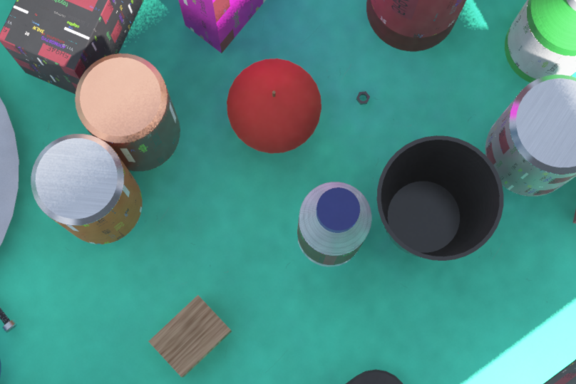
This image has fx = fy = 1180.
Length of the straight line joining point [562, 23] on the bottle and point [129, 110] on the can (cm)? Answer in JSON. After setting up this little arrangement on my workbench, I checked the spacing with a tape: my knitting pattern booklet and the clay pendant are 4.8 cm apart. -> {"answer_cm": 31.8}
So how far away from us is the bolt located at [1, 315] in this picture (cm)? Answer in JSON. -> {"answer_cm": 92.6}
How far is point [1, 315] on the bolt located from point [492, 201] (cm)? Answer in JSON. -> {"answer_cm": 39.1}
